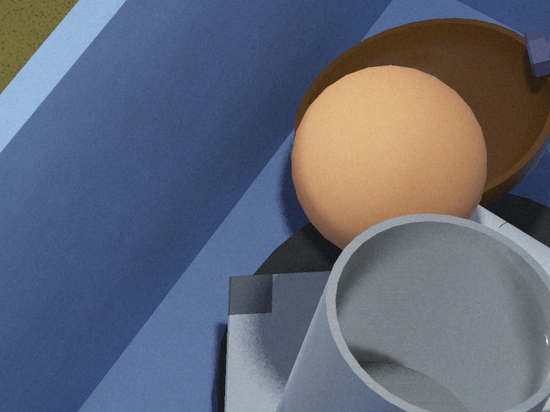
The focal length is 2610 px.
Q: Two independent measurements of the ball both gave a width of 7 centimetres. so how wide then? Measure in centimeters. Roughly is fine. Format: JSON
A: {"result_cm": 7}
